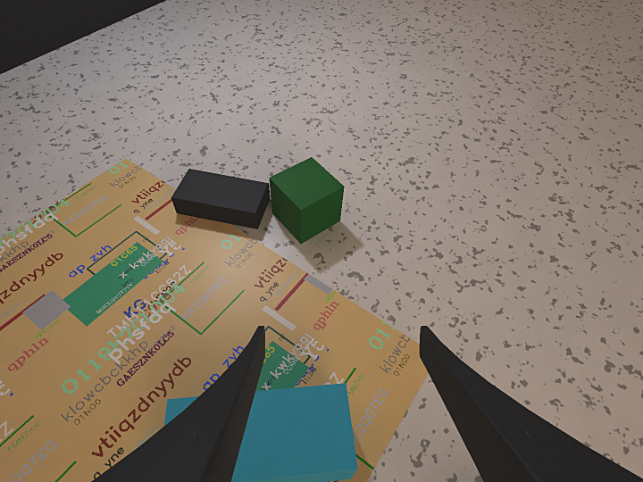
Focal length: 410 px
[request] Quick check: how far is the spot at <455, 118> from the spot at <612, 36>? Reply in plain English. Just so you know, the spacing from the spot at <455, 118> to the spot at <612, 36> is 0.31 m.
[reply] The vector from the spot at <455, 118> to the spot at <612, 36> has a length of 0.31 m.
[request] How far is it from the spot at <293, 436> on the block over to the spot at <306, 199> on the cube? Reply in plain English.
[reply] The distance from the spot at <293, 436> on the block to the spot at <306, 199> on the cube is 0.151 m.
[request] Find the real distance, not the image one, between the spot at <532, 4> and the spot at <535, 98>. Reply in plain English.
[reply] The direct distance between the spot at <532, 4> and the spot at <535, 98> works out to 0.246 m.
